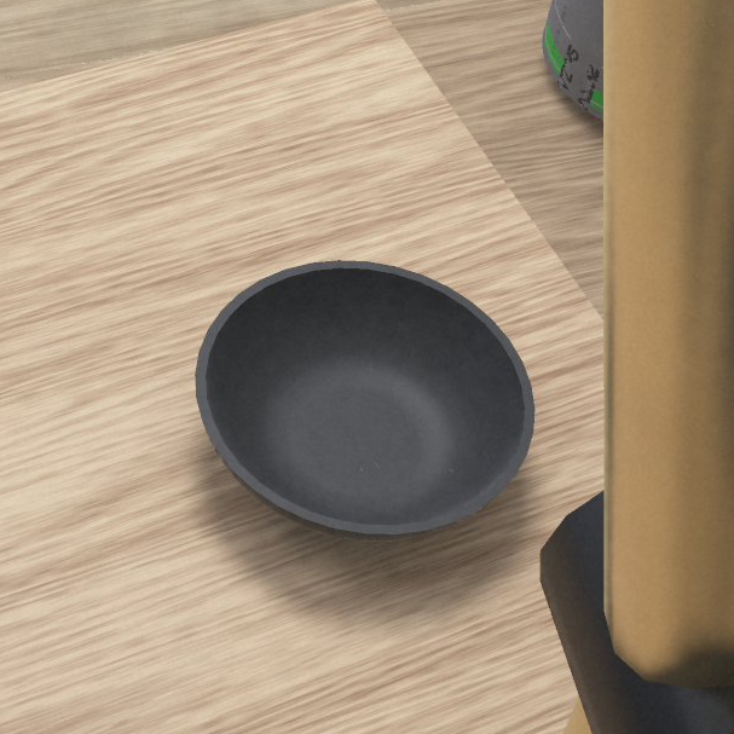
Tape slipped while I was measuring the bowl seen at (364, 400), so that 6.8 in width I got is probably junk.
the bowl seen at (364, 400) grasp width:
3.8 in
